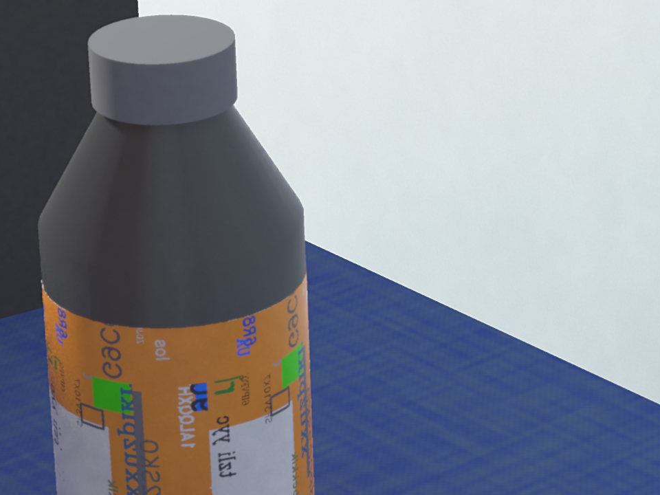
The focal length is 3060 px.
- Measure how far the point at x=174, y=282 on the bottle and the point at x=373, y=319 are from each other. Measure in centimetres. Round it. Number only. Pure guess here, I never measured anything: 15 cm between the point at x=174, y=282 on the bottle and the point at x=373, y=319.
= 19
